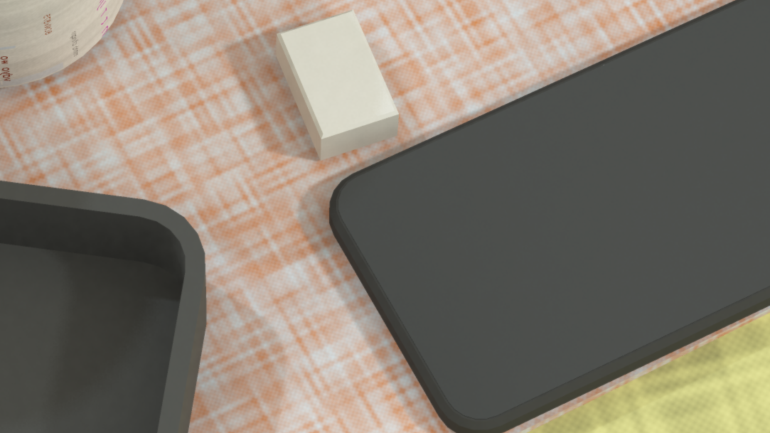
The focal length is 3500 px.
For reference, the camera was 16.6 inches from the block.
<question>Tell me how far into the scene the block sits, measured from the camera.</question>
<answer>16.6 inches</answer>
